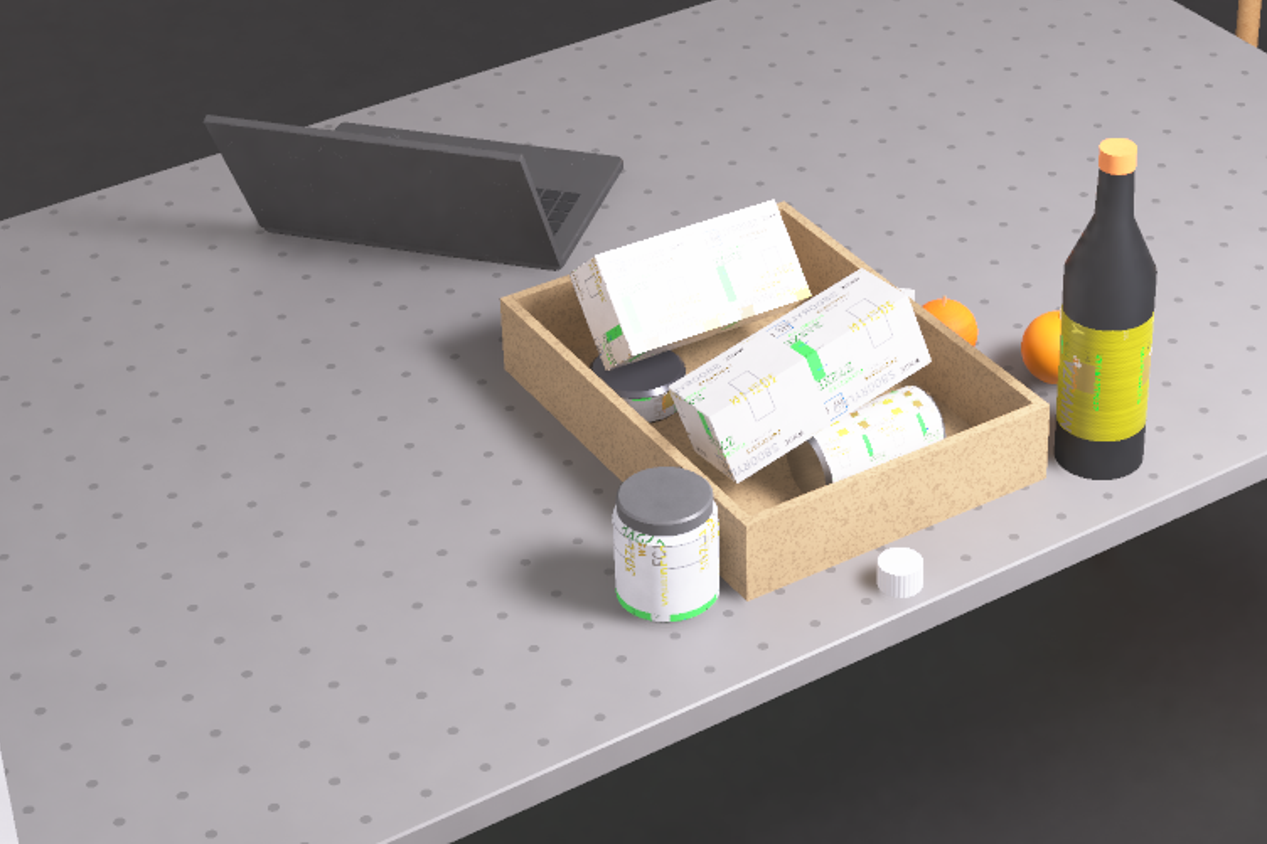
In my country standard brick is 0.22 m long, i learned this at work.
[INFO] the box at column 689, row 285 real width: 0.09 m
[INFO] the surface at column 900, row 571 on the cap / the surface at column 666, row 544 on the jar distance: 0.2 m
